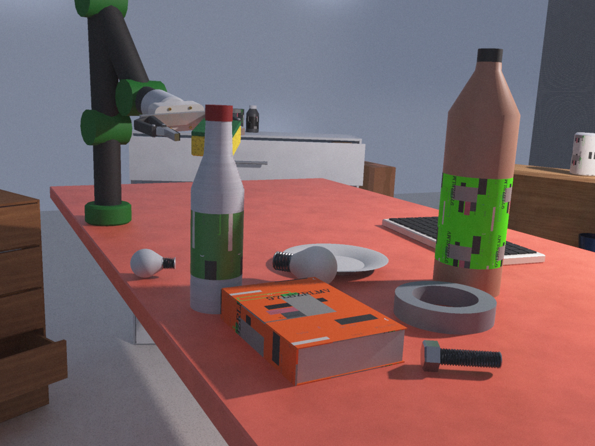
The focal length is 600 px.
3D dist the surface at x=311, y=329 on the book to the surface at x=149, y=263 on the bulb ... 31 centimetres
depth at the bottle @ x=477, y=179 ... 74 centimetres
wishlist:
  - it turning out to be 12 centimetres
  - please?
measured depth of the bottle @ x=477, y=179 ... 74 centimetres
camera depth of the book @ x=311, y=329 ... 56 centimetres
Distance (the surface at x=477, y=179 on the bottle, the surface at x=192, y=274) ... 36 centimetres
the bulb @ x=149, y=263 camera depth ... 78 centimetres
